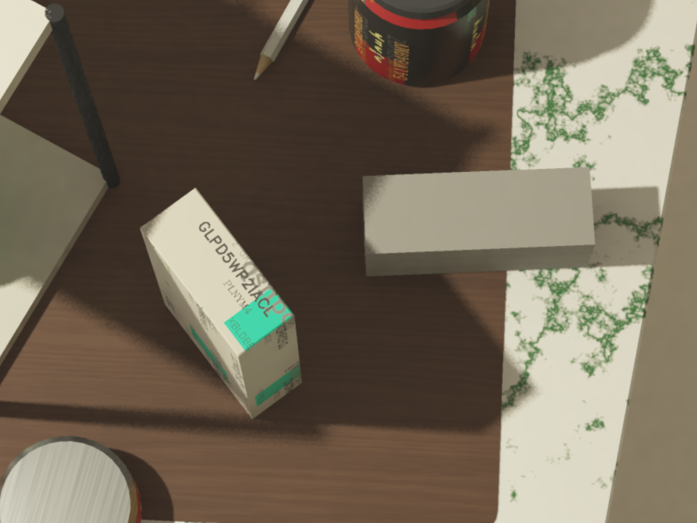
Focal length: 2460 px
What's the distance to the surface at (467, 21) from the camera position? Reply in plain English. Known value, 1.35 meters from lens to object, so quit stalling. According to the information above, 1.35 meters.
